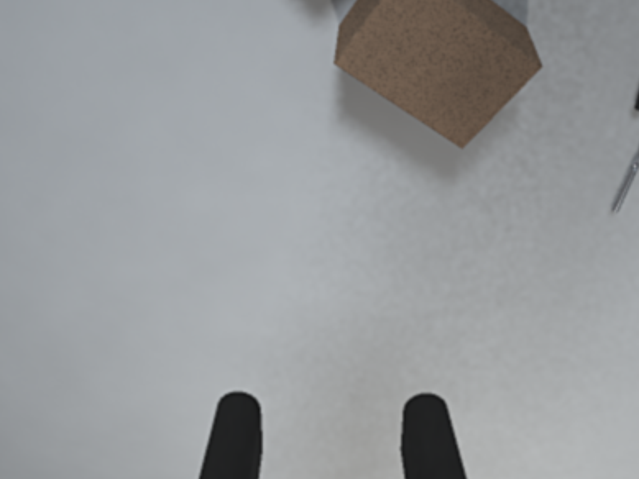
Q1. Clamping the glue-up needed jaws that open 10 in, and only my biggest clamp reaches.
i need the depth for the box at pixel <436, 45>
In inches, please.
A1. 11.1 in.

